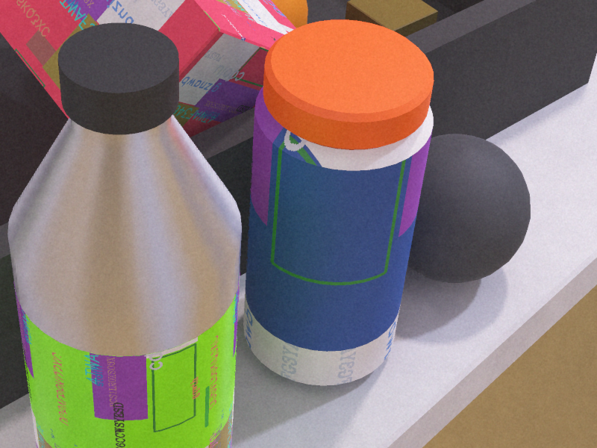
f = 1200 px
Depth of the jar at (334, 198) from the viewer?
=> 39.7 centimetres
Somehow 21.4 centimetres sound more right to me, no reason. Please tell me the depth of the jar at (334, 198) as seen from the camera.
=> 39.7 centimetres
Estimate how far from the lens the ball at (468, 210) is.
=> 47.4 centimetres
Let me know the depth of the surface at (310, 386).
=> 47.1 centimetres
